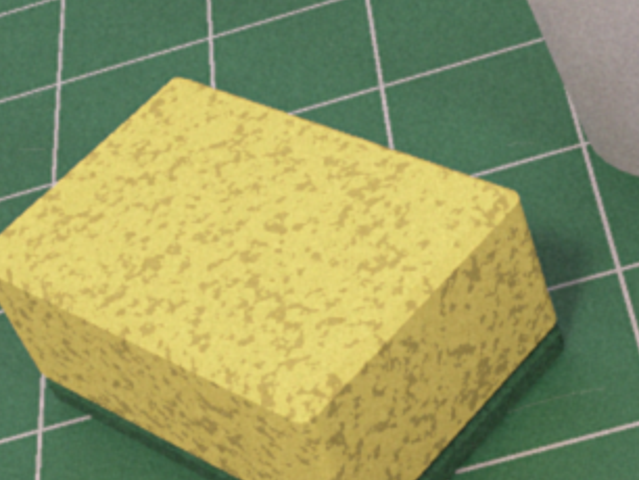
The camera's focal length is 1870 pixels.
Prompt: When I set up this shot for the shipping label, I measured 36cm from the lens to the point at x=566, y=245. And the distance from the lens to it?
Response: 36cm

